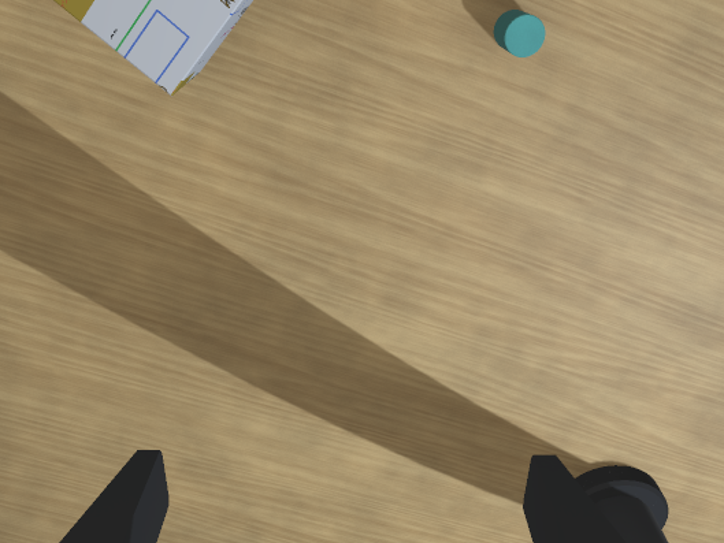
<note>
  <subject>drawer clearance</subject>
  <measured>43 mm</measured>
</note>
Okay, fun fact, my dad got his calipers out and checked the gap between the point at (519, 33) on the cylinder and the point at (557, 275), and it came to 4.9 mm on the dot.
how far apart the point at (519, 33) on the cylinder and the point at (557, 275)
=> Roughly 175 mm. The 4.9 mm figure must have the wrong number or unit.
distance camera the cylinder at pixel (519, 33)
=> 355 mm
